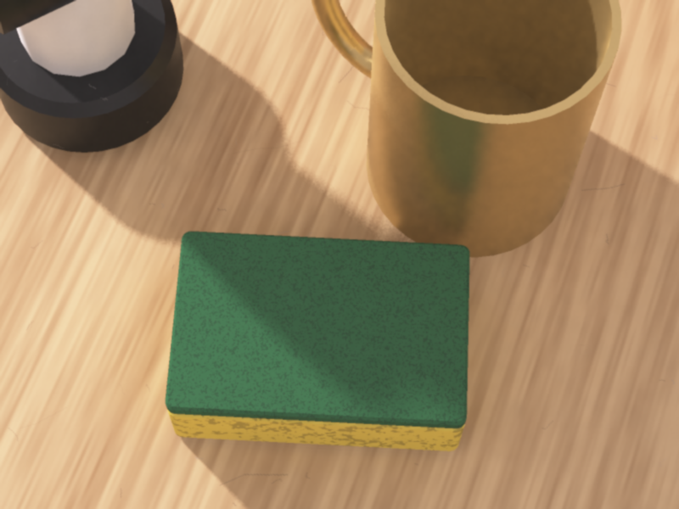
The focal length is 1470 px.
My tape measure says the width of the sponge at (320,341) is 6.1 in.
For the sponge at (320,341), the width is 6.1 in.
